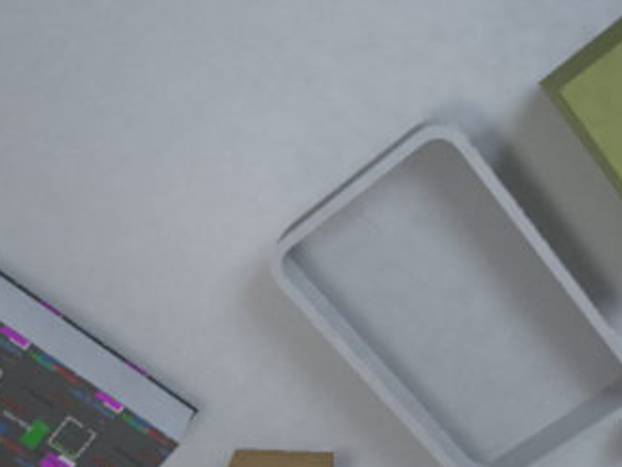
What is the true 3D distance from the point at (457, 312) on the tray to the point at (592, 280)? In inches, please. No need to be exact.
3 inches

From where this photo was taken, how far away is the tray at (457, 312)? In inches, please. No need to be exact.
13 inches

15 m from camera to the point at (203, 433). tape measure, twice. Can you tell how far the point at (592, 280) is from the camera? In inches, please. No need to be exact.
13 inches

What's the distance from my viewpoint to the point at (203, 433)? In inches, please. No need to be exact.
15 m can't be right. It looks like about 15 inches.

